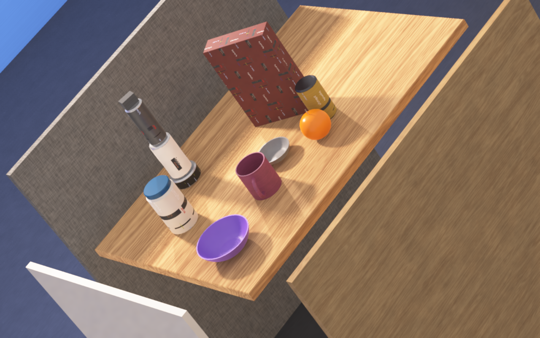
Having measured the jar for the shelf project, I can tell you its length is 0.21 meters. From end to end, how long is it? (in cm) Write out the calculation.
Physical size = 21.0 cm (your figure)
There's nothing to calculate: the length is 21.0 cm.
